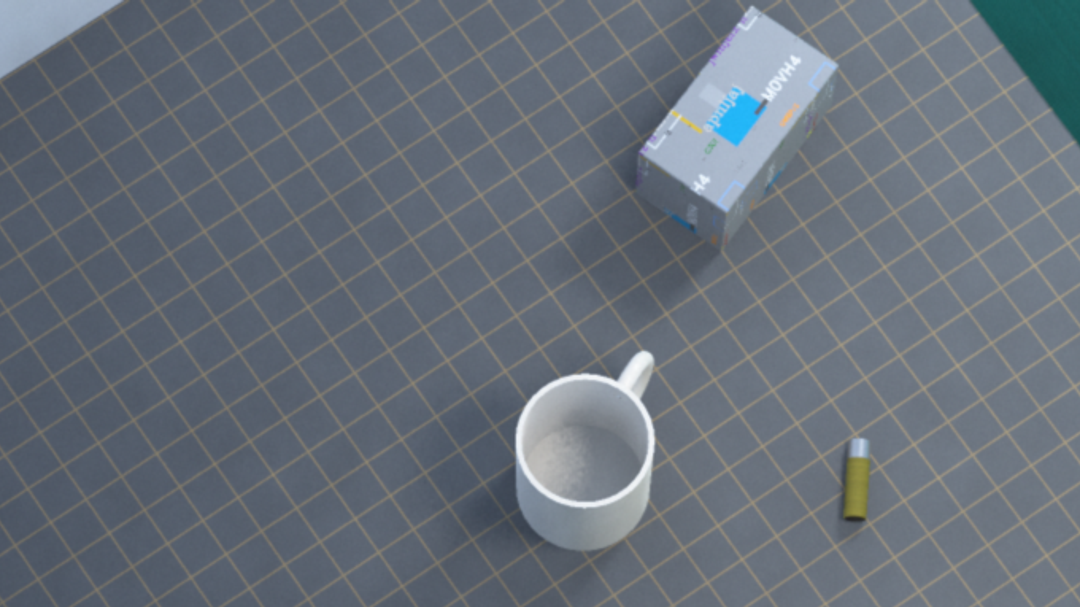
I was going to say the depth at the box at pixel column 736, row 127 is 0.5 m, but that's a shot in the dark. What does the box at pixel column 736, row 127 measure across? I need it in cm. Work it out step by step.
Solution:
Distance ≈ 265.5 cm
Opposite edges: (686, 89), (784, 164)
Size in pixels = √((784 - 686)² + (164 - 89)²) = 123 px
Focal length ≈ 4320 px
True size = distance · size in pixels / focal length = 265.5 · 123 / 4320 = 7.6 cm
